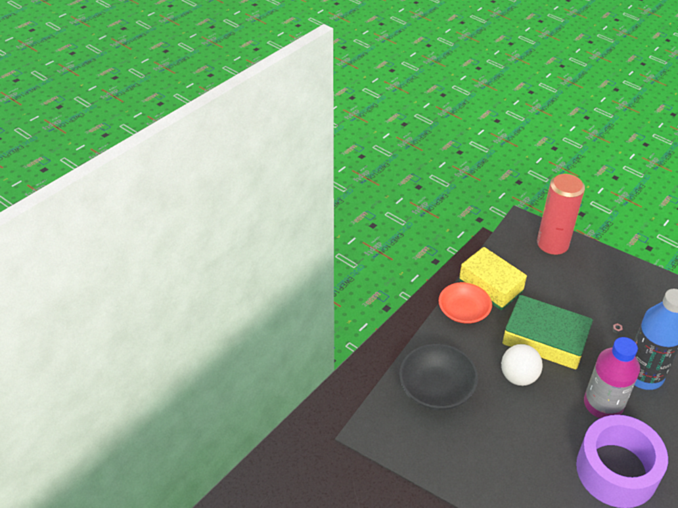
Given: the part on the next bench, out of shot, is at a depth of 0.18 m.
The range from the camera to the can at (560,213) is 1.311 m.
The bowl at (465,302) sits 1.286 m from the camera.
